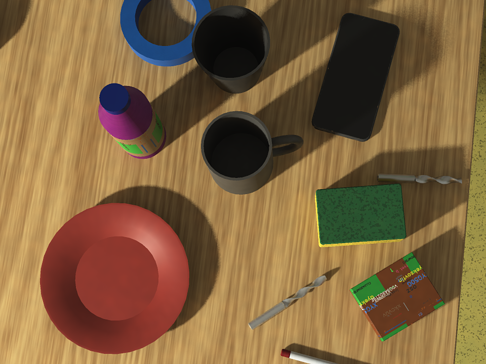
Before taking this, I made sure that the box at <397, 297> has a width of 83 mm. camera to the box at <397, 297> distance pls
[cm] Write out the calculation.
True span = 8.3 cm (your figure)
Edges: (365, 315), (427, 278)
Apparent span = √((427 - 365)² + (315 - 278)²) = 72 px
Focal length ≈ 840 px
Depth = focal length · true span / apparent span = 840 · 8.3 / 72 = 96.8 cm
